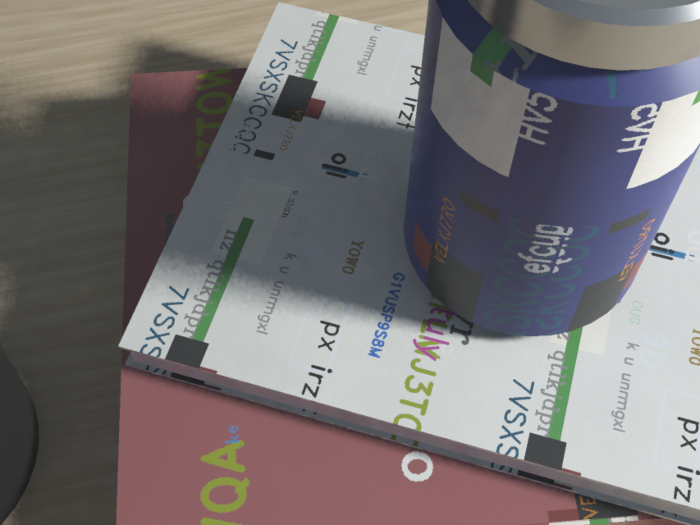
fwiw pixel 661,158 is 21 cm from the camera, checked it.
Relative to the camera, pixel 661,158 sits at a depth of 21 cm.
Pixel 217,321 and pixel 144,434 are 3.5 cm apart.
